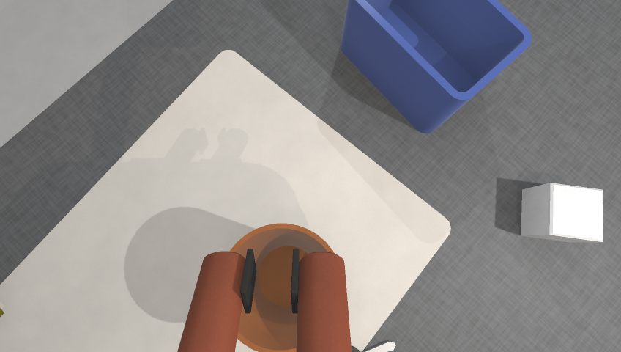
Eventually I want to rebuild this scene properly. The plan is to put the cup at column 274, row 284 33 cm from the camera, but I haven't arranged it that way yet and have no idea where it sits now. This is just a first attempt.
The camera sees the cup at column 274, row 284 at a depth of 28.5 cm.
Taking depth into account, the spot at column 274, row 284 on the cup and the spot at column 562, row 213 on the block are 22.2 cm apart.
